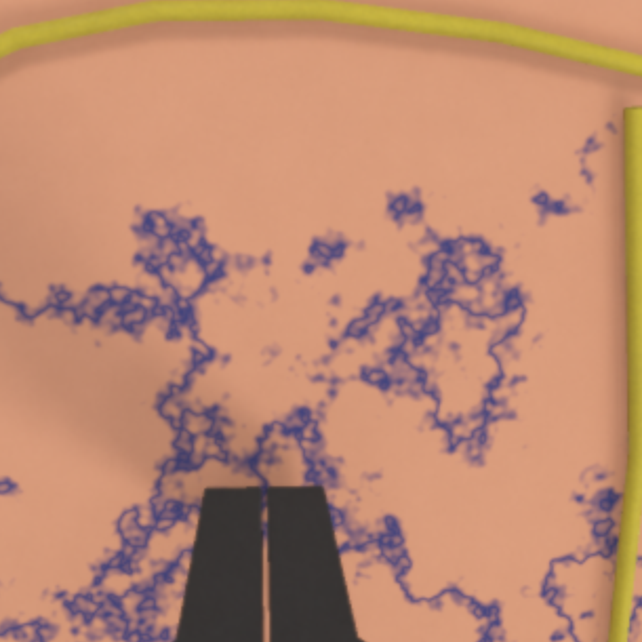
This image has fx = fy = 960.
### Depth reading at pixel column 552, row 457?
around 0.171 meters

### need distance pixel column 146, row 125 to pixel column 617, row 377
around 0.09 meters

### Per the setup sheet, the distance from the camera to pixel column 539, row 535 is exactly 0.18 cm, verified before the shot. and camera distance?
I think there's been a mix-up: it looks like 0.176 meters, not 0.18 cm.

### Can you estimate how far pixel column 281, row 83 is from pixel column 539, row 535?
around 0.091 meters

